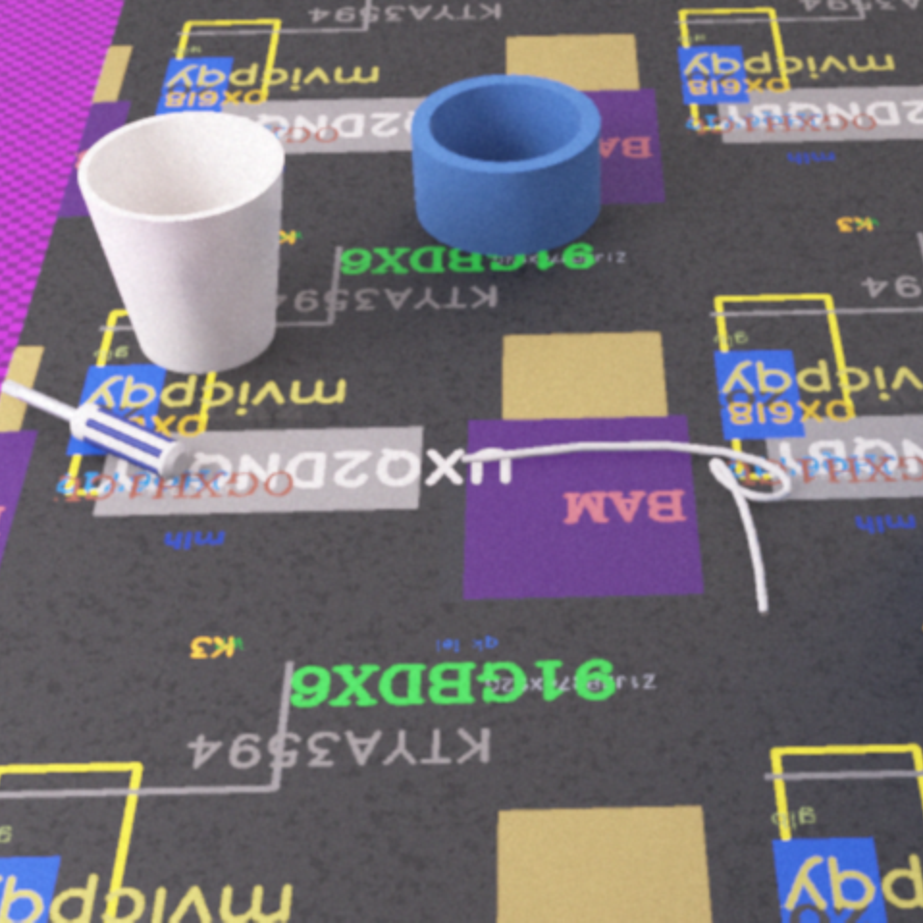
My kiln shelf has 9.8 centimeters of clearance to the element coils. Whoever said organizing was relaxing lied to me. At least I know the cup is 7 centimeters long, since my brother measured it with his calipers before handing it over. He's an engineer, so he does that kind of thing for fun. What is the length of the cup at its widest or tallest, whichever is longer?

7 centimeters

